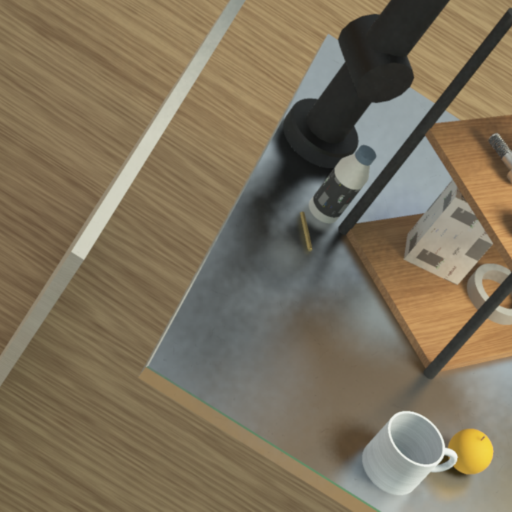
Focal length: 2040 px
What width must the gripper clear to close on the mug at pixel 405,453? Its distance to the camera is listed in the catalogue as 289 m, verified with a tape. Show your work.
289 m can't be right, so I'll go by the picture.
Distance from the camera ≈ 288.6 cm
Endpoints: (371, 479), (437, 429)
Apparent span = √((437 − 371)² + (479 − 429)²) = 83 px
Physical span = distance from the camera × apparent span / focal length = 288.6 × 83 / 2040 = 11.7 cm
